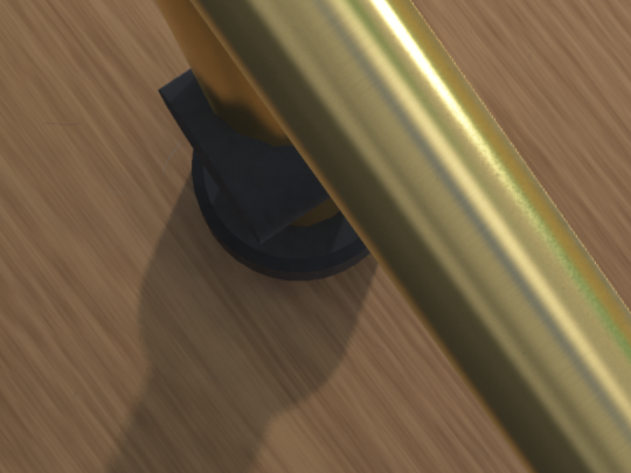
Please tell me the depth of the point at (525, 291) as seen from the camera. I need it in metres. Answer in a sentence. The camera is 0.575 meters from the point at (525, 291).
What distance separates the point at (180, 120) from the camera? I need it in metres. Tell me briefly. Roughly 0.731 meters.
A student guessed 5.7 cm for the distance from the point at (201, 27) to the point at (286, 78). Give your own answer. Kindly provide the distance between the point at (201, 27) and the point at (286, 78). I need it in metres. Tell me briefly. Straight line: 0.086 meters.
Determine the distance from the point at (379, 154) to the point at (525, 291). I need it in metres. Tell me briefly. Roughly 0.045 meters in a straight line.
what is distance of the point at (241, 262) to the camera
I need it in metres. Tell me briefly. 0.867 meters.
